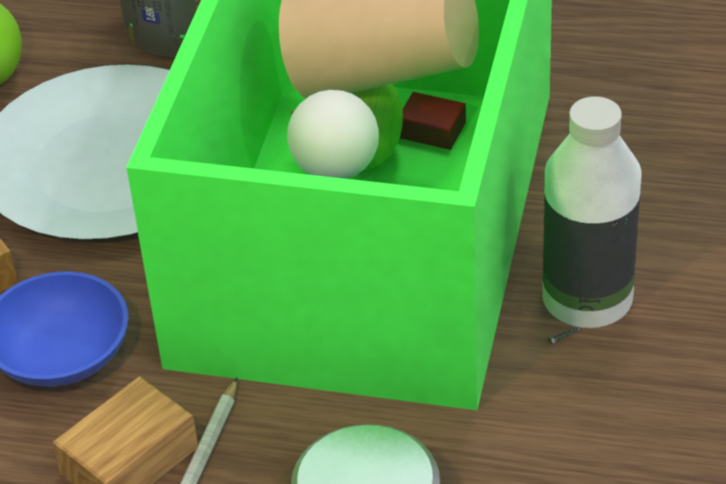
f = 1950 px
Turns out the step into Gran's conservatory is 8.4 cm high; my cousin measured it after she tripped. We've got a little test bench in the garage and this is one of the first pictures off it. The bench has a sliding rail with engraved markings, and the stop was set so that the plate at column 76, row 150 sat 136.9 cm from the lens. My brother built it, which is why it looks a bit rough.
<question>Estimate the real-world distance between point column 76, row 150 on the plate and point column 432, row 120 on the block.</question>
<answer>25.2 cm</answer>
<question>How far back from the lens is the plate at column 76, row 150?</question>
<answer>136.9 cm</answer>
